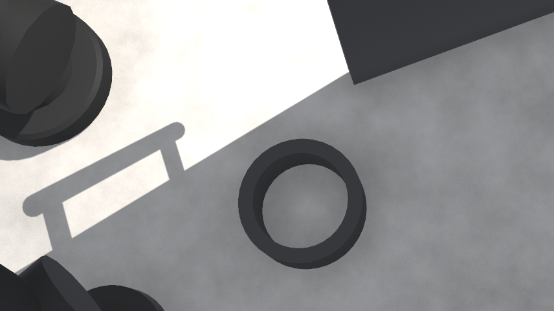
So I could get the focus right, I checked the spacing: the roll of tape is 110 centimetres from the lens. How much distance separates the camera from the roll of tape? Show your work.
Depth ≈ 110.0 cm (your figure)
So the depth is 110.0 cm.
